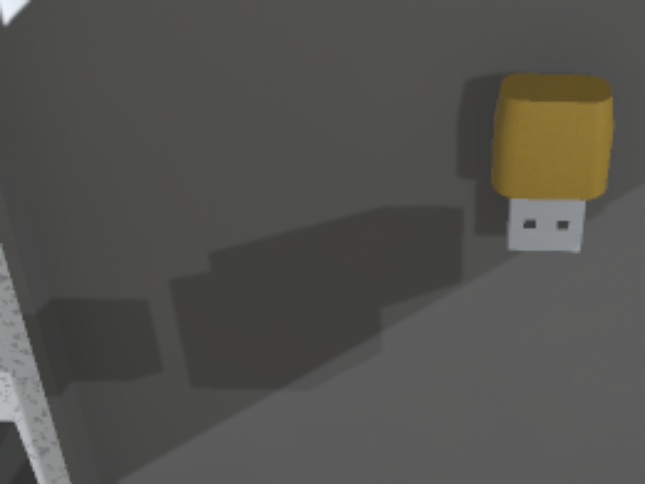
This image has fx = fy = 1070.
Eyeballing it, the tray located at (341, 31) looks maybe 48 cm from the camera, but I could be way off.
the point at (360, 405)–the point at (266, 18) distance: 8.3 cm
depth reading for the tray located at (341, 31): 16 cm
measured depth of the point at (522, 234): 17.1 cm
